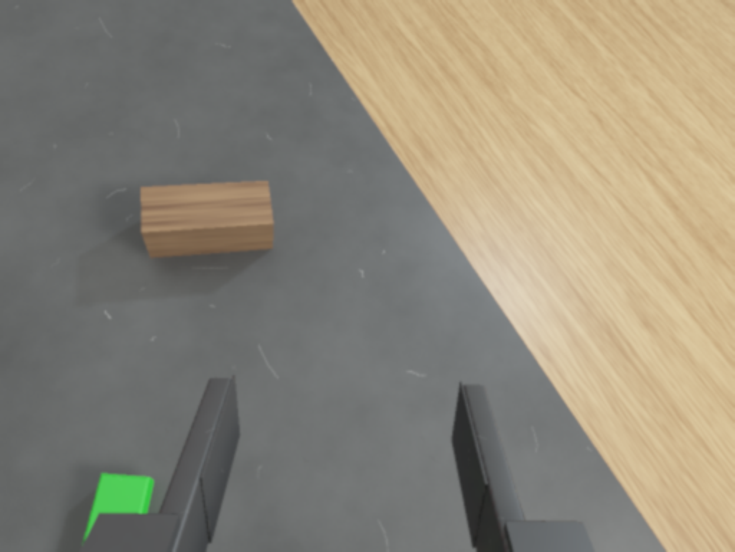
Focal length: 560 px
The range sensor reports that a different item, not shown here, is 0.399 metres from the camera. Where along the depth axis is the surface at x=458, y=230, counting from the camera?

About 1.394 metres.

